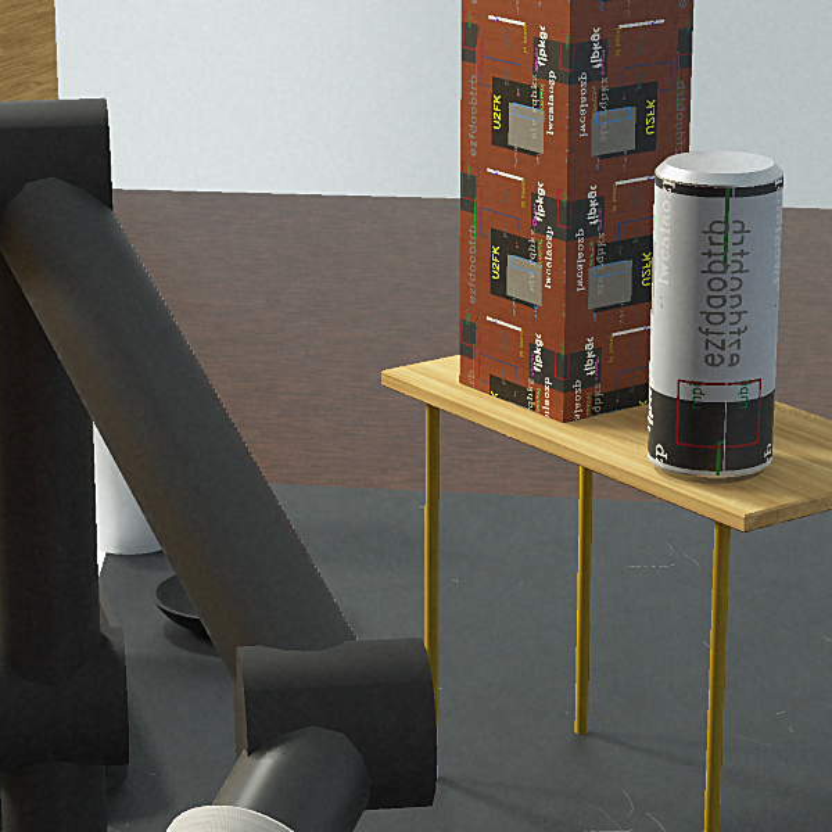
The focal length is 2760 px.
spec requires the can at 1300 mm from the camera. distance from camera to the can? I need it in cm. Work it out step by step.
Physical size ≈ 13.9 cm
Endpoints: (709, 483), (719, 152)
Size in the image = √((719 - 709)² + (483 - 152)²) = 331 px
Depth = focal length × physical size / size in the image = 2760 × 13.9 / 331 = 115.9 cm
